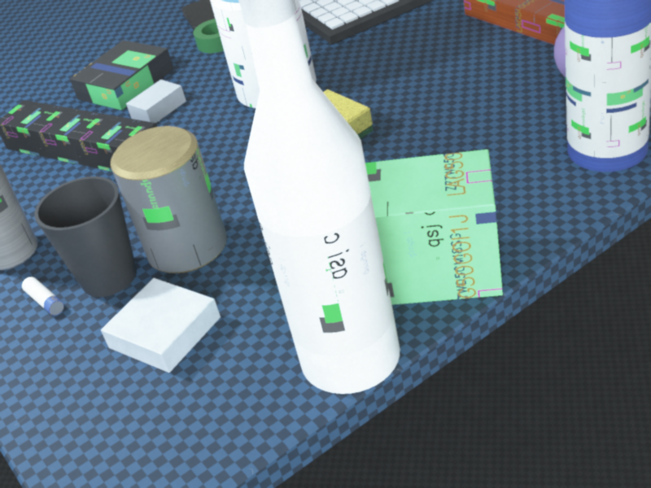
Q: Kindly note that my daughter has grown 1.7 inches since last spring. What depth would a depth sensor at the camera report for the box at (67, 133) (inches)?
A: 38.7 inches
